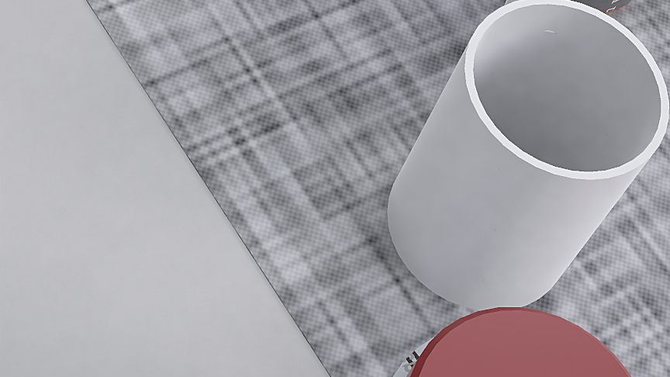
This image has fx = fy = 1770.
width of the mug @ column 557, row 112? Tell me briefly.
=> Roughly 72 millimetres.
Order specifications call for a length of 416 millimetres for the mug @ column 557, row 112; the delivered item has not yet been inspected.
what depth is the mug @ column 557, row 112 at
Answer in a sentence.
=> Its depth is about 679 millimetres.
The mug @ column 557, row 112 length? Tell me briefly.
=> About 125 millimetres.
